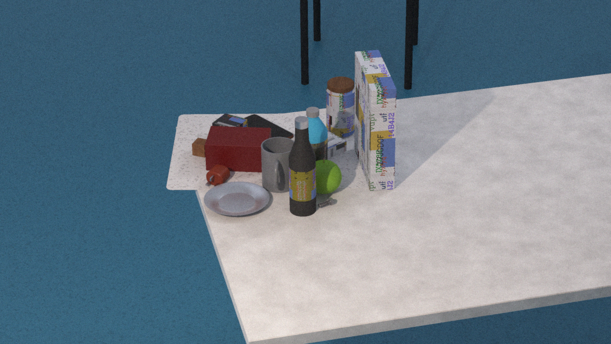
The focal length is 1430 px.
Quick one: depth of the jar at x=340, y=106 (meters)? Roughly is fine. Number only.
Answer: 3.5
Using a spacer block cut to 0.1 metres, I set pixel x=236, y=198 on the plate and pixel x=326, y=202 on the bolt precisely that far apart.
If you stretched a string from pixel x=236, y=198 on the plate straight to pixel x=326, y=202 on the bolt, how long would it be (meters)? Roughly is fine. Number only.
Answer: 0.1
